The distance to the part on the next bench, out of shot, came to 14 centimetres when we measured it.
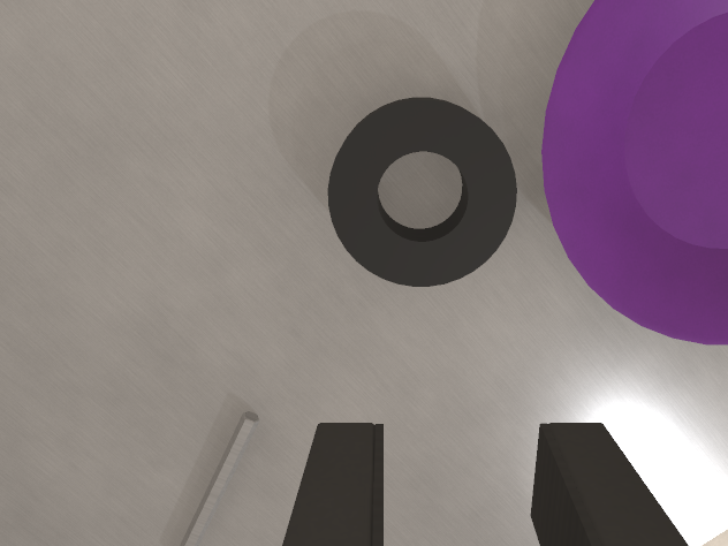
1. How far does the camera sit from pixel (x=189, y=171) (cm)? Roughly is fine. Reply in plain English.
Pixel (x=189, y=171) has a depth from the camera of 24 centimetres.
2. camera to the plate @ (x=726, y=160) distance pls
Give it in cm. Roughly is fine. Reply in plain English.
The range from the camera to the plate @ (x=726, y=160) is 23 centimetres.
